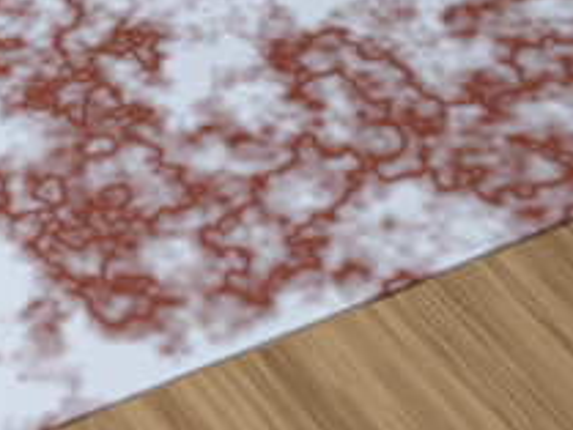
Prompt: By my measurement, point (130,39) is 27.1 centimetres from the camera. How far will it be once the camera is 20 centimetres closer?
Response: 7.1 centimetres.

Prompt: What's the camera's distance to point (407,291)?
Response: 23.7 centimetres.

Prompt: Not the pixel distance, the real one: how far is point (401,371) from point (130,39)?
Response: 9 centimetres.

